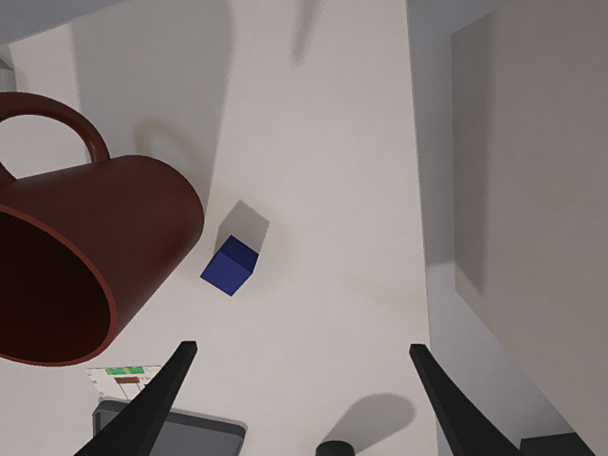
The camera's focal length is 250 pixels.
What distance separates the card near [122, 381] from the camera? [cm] Estimated at 28.5 cm.
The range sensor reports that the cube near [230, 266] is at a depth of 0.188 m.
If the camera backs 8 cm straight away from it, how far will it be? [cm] It works out to 26.8 cm.
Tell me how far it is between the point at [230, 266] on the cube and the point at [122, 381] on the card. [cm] I get 23.1 cm.
